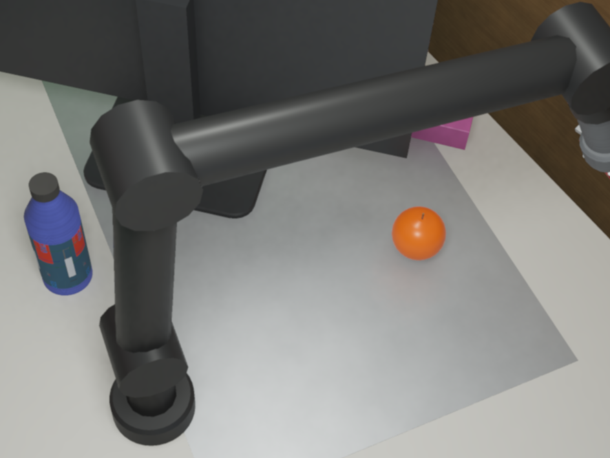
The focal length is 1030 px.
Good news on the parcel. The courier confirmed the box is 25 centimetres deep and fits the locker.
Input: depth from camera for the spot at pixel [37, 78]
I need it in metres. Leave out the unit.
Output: 1.257
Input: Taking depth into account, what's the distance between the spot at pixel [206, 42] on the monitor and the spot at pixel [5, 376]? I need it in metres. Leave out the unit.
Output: 0.426
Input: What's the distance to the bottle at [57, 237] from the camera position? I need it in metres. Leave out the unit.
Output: 1.09
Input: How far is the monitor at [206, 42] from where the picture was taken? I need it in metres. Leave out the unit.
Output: 1.135
